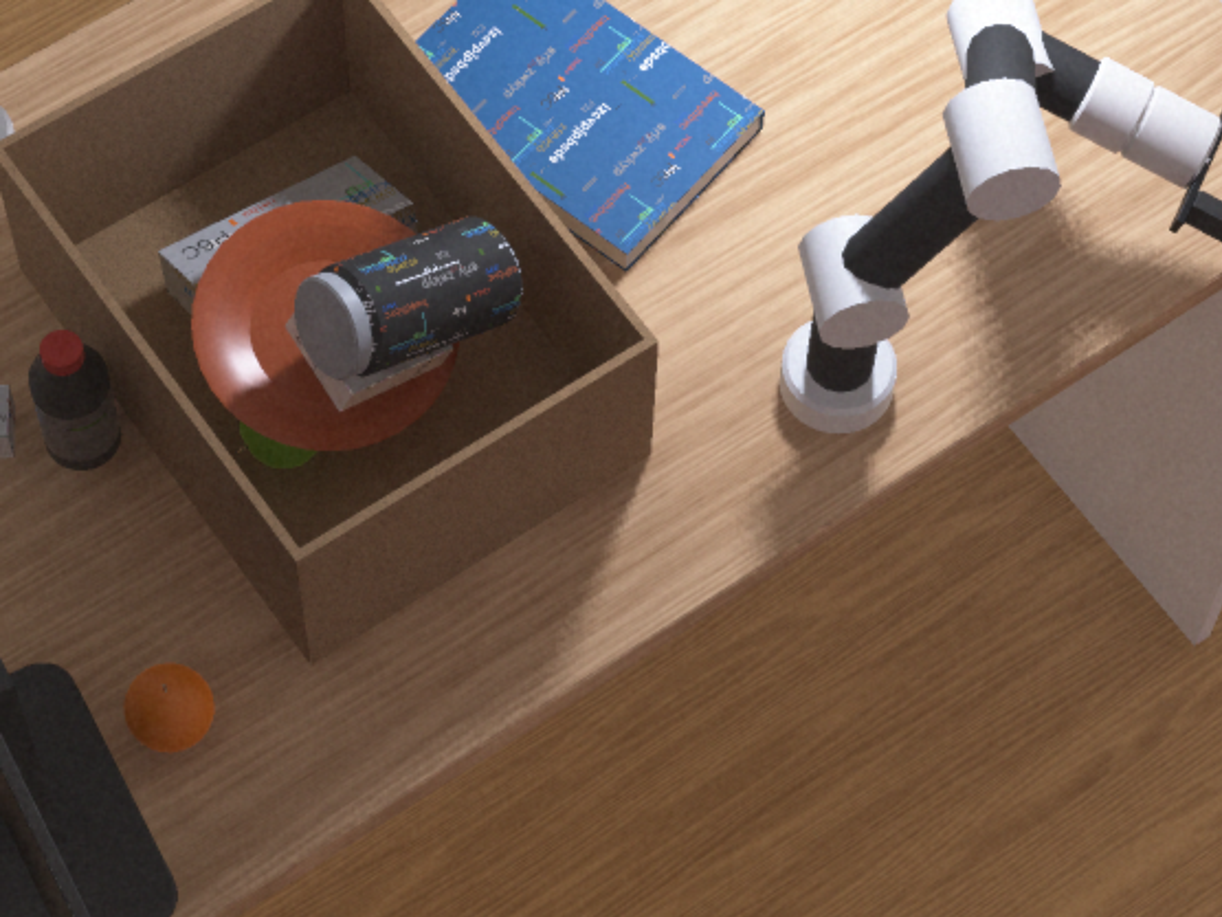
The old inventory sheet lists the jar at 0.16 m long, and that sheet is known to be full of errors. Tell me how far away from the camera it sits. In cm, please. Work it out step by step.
True size ≈ 16.0 cm
Edge pixels: (302, 337), (514, 258)
Size in pixels = sqrt((514 - 302)^2 + (337 - 258)^2) = 226 px
Focal length ≈ 3400 px
Distance from the camera = focal length * true size / size in pixels = 3400 * 16.0 / 226 = 240.7 cm
